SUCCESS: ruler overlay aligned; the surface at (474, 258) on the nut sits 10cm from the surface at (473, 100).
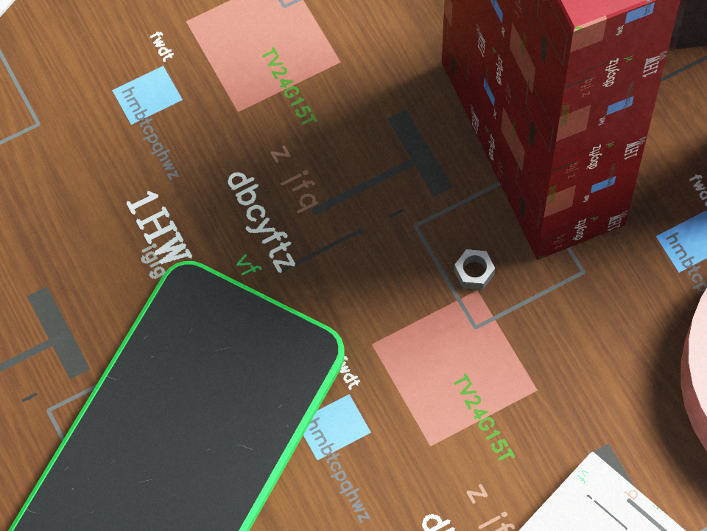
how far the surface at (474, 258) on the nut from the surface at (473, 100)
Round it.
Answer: 10cm
